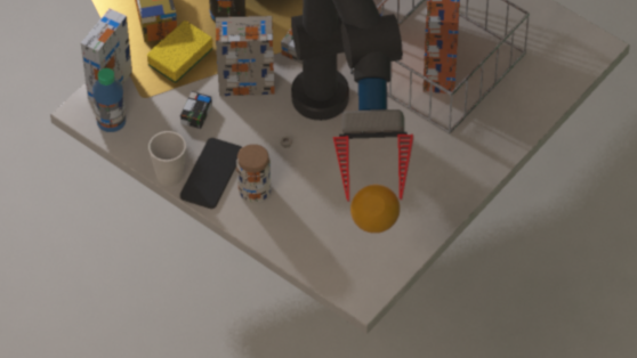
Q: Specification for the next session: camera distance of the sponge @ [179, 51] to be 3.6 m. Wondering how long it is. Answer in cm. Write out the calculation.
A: Depth ≈ 484.4 cm
Edge pixels: (158, 71), (202, 30)
Size in pixels = sqrt((202 - 158)^2 + (71 - 30)^2) = 60 px
Focal length ≈ 2550 px
True size = depth * size in pixels / focal length = 484.4 * 60 / 2550 = 11.4 cm
